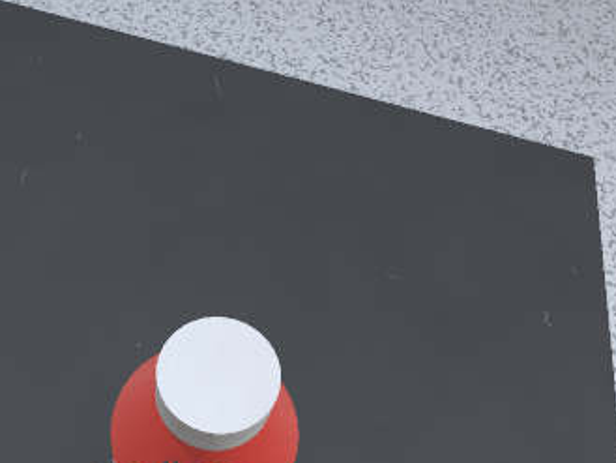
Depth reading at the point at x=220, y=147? Roughly 36.9 cm.
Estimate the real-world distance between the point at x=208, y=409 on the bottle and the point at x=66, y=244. It's about 19.7 cm.
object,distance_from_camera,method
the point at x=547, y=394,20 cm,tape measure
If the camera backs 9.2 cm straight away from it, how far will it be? That comes to 29.2 cm.
